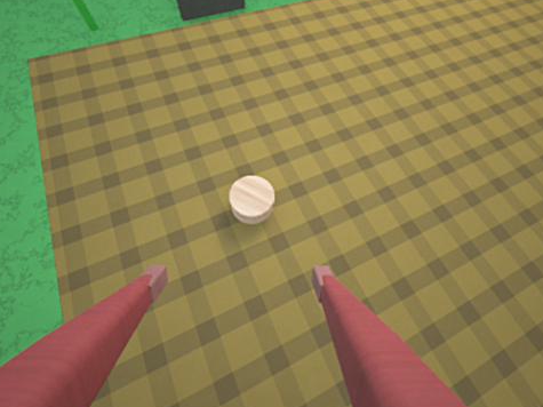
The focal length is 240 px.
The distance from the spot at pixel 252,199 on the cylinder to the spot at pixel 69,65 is 12.3 inches.
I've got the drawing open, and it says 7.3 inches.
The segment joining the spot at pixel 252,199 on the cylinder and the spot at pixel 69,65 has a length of 7.3 inches.
